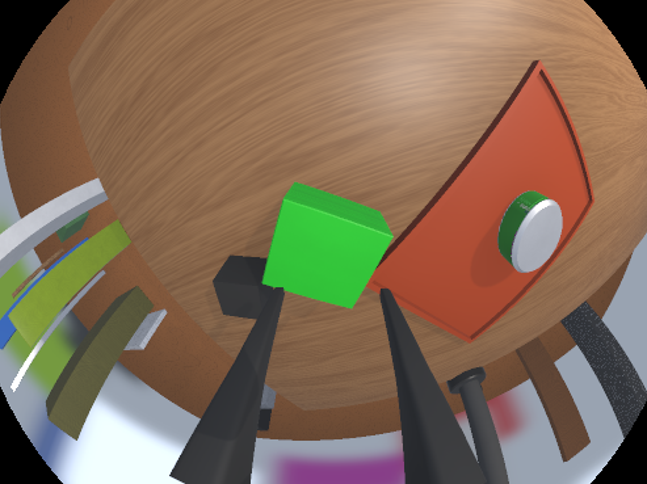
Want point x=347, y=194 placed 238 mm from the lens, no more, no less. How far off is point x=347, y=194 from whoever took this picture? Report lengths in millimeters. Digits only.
177
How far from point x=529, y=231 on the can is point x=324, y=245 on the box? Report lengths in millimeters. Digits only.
190
